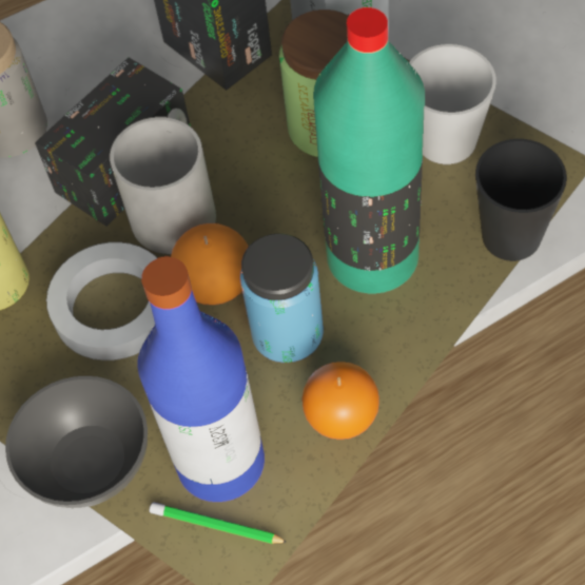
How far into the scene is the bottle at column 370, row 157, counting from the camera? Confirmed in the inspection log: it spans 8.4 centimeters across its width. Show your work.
Actual size = 8.4 cm (as stated)
Edge pixels: (317, 150), (422, 150)
Apparent size = 422 - 317 = 105 px
Focal length ≈ 1220 px
Distance from the camera = focal length · actual size / apparent size = 1220 · 8.4 / 105 = 97.6 cm
